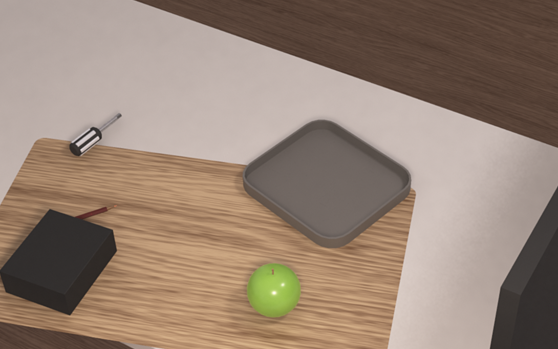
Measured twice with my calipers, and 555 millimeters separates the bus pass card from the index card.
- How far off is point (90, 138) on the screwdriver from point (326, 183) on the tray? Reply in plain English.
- About 388 millimeters.
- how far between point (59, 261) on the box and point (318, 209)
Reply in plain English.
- Around 393 millimeters.
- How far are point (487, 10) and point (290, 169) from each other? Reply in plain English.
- About 1563 millimeters.
